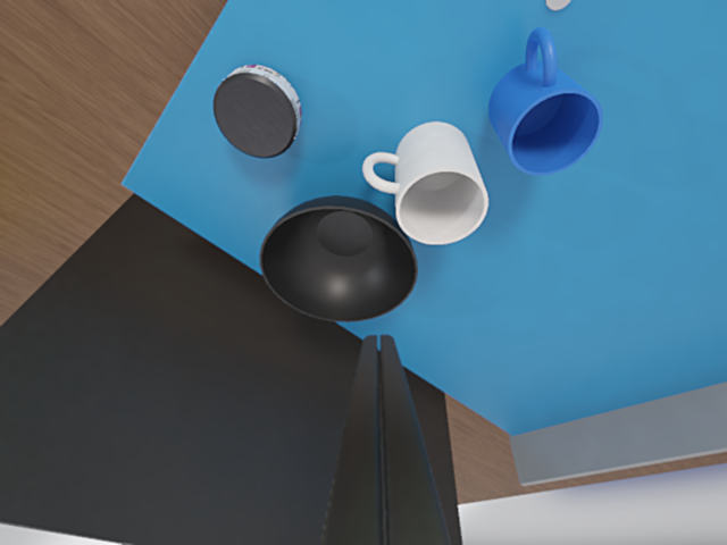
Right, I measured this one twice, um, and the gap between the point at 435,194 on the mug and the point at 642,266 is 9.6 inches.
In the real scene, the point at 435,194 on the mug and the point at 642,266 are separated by 9.6 inches, point to point.
